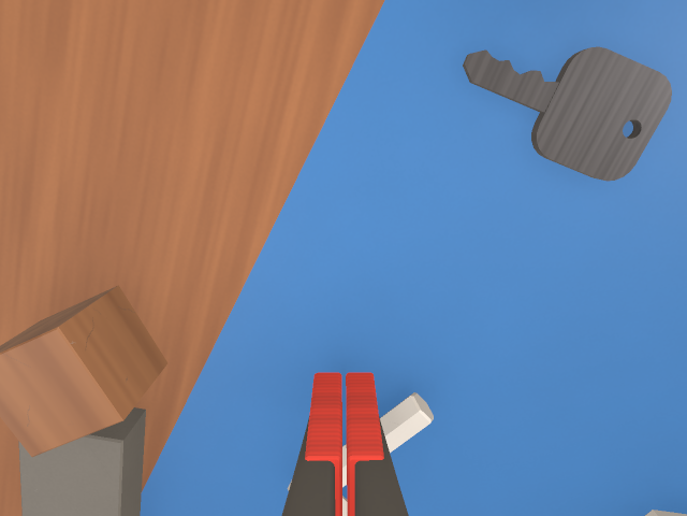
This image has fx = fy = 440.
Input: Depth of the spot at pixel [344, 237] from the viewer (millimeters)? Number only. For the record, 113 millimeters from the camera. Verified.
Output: 113
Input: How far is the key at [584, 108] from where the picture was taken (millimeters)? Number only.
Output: 100
